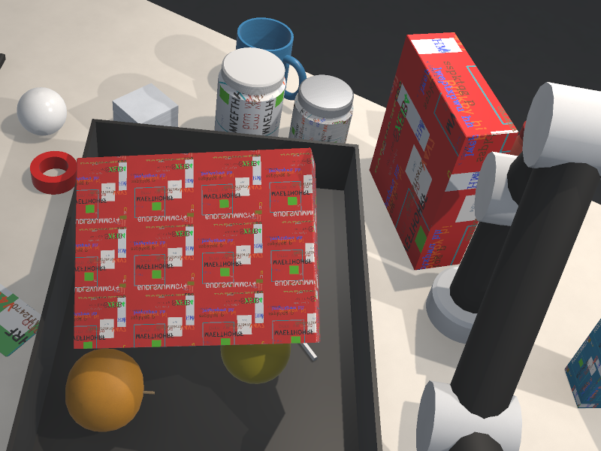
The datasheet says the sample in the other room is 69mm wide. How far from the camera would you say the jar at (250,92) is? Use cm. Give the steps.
True size ≈ 7.6 cm
Edges: (217, 87), (283, 94)
Size in the image = √((283 − 217)² + (94 − 87)²) = 66 px
Focal length ≈ 790 px
Depth = focal length × true size / size in the image = 790 × 7.6 / 66 = 91.0 cm
